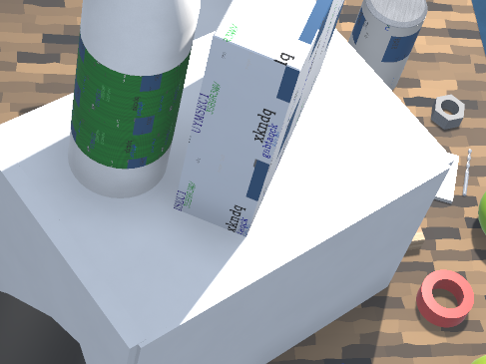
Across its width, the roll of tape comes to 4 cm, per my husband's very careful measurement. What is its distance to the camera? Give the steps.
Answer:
True size ≈ 4.0 cm (given)
Opposite edges: (420, 286), (469, 311)
Size in the image = sqrt((469 - 420)^2 + (311 - 286)^2) = 55 px
Focal length ≈ 1220 px
Depth = focal length * true size / size in the image = 1220 * 4.0 / 55 = 88.7 cm
